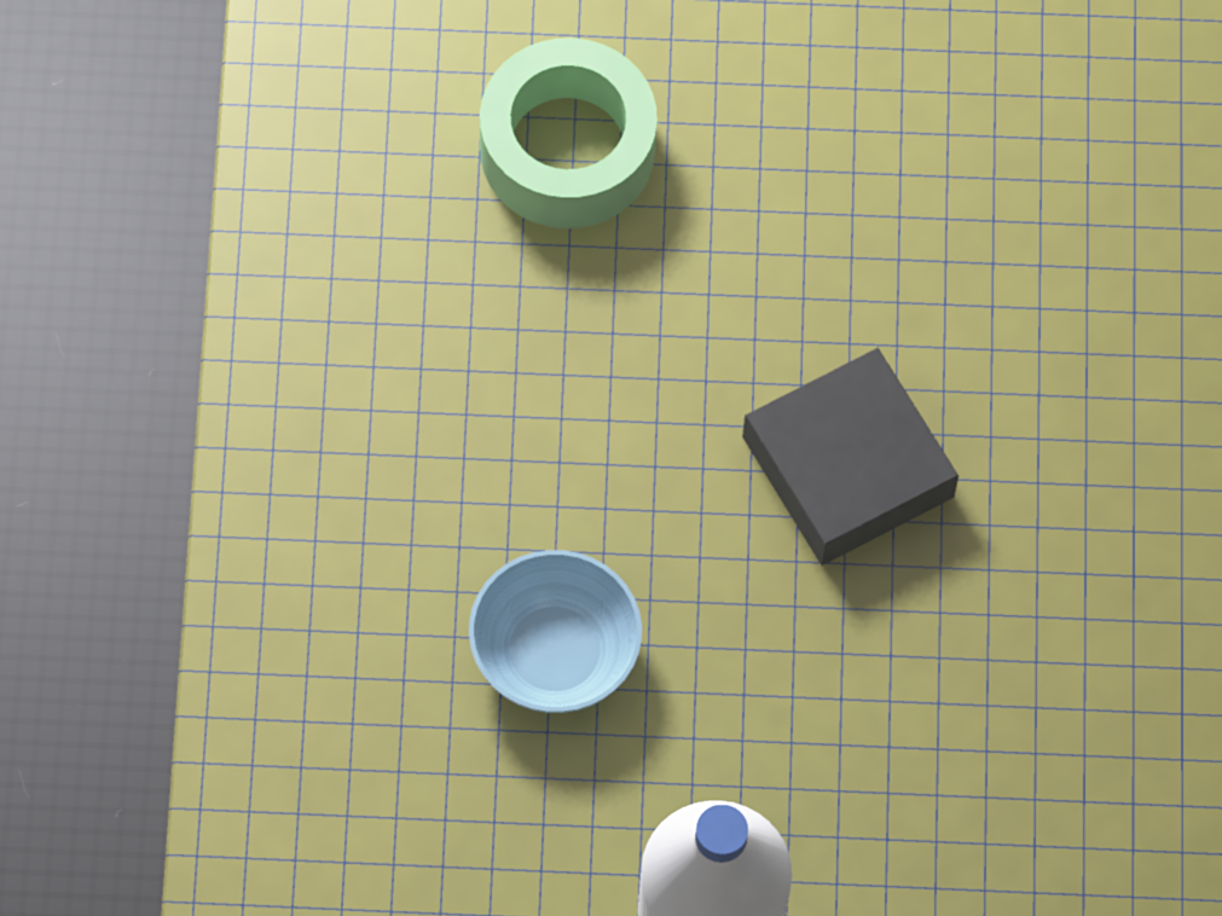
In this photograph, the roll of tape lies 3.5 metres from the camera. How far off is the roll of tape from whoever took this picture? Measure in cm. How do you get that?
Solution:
Depth ≈ 350.0 cm (your figure)
No estimate is needed, so the answer is 350.0 cm.
